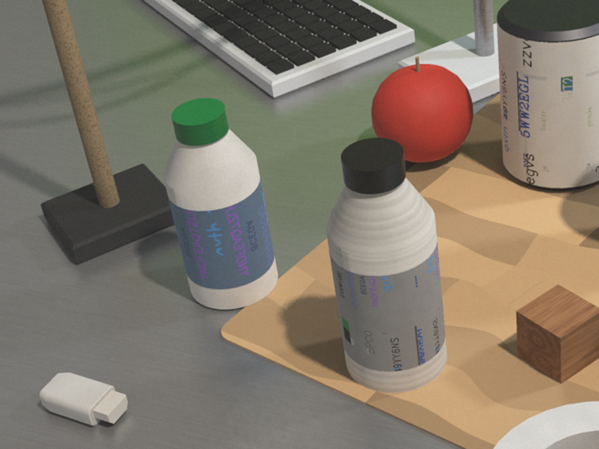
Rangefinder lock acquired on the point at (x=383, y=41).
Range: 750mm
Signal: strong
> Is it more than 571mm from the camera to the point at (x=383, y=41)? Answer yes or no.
Yes
